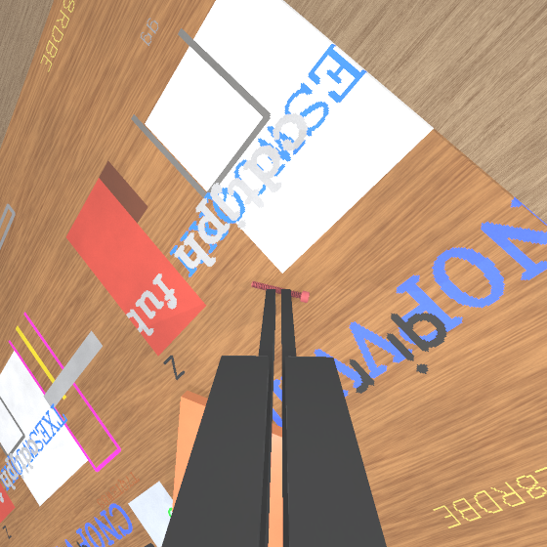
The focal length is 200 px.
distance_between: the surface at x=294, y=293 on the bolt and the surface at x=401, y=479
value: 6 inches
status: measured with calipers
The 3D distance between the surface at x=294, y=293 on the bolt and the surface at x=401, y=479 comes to 6 inches.
